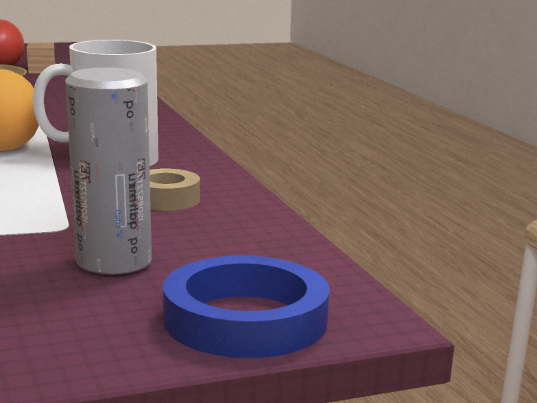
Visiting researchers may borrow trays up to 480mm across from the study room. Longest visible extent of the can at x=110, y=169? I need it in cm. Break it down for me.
Depth ≈ 65.8 cm
Edges: (105, 67), (117, 276)
Span in pixels = √((117 - 105)² + (276 - 67)²) = 209 px
Focal length ≈ 980 px
True span = depth · span in pixels / focal length = 65.8 · 209 / 980 = 14.0 cm
